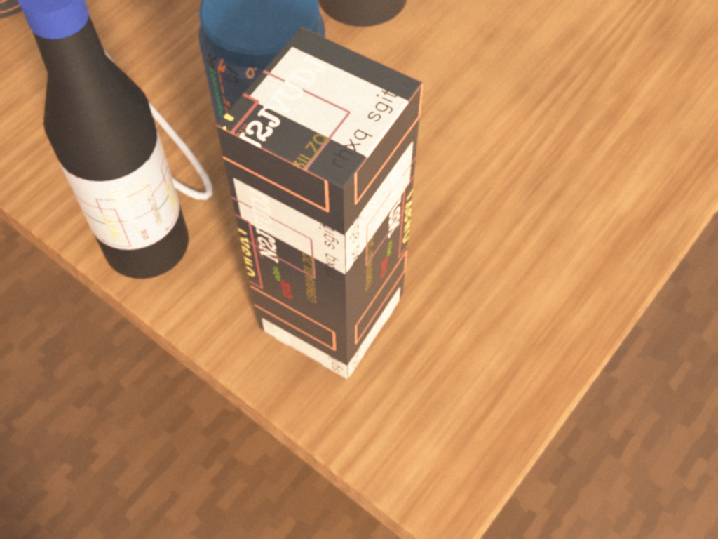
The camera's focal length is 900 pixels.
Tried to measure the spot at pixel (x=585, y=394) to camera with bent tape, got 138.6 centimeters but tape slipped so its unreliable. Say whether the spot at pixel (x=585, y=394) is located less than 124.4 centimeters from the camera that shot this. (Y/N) N
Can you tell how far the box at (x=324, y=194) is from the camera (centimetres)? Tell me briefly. The box at (x=324, y=194) sits about 40.9 centimeters away.
